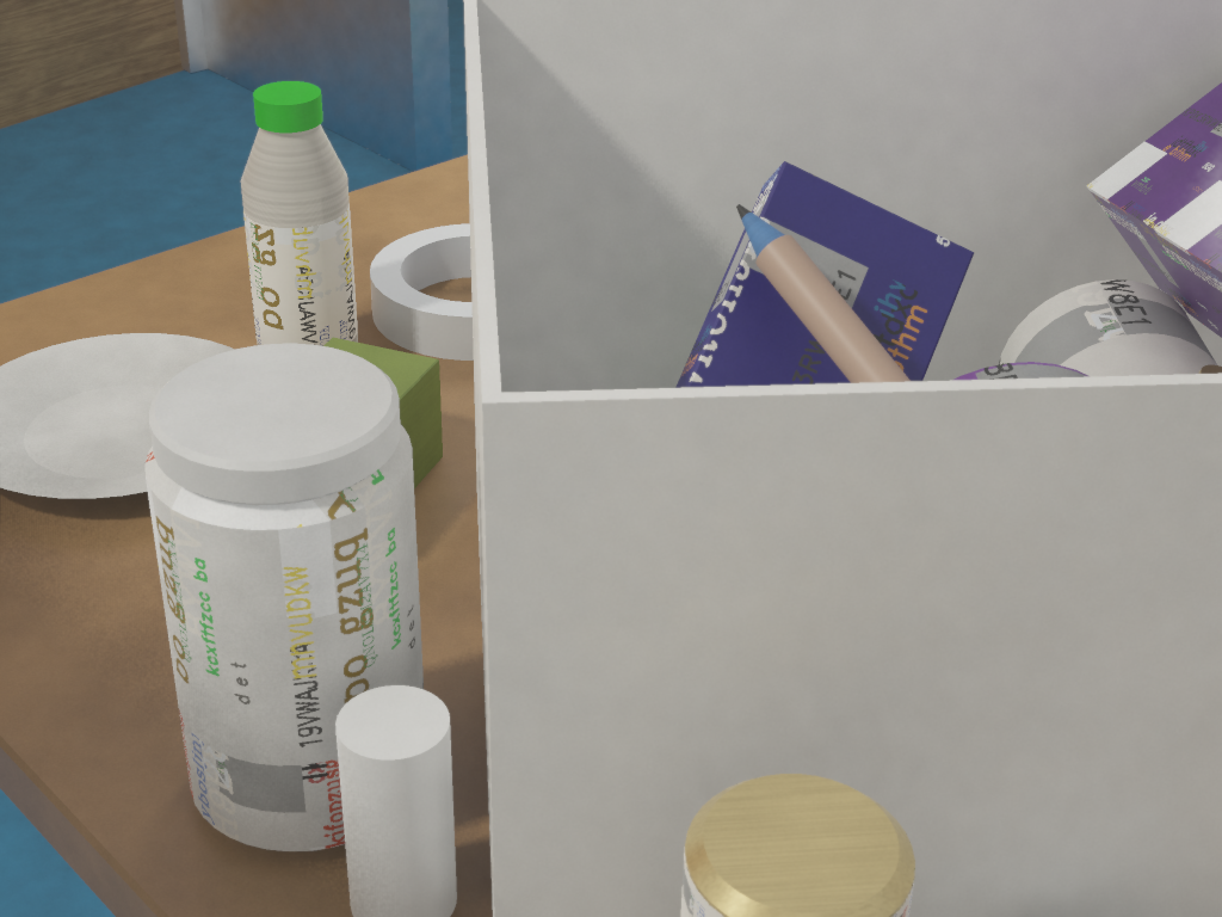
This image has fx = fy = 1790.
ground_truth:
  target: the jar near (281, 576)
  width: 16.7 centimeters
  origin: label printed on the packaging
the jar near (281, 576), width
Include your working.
Actual size: about 16.7 cm (from the question)
Answer: 16.7 cm
